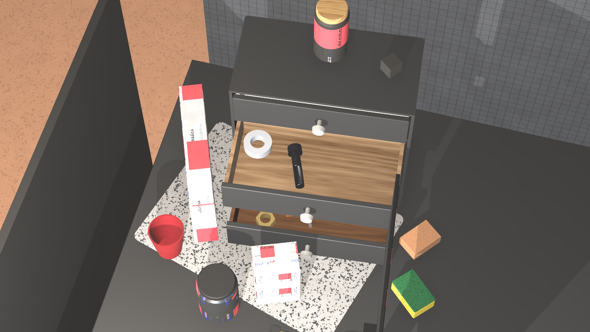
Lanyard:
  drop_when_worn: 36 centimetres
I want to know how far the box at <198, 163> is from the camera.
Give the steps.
Real size: about 35.4 cm
Opposite edges: (189, 85), (205, 241)
Size in pixels = sqrt((205 - 189)^2 + (241 - 85)^2) = 157 px
Focal length: about 1240 px
Distance = focal length * real size / size in pixels = 1240 * 35.4 / 157 = 279.6 cm
